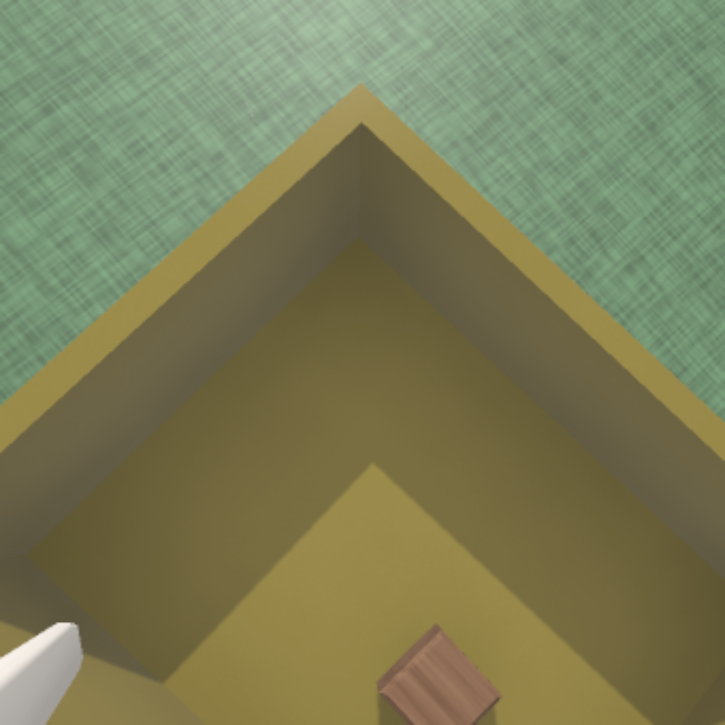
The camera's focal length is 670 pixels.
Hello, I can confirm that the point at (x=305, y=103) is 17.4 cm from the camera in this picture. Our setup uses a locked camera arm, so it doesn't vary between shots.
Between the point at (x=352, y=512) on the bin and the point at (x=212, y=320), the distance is 5.2 cm.
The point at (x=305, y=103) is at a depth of 17.4 cm.
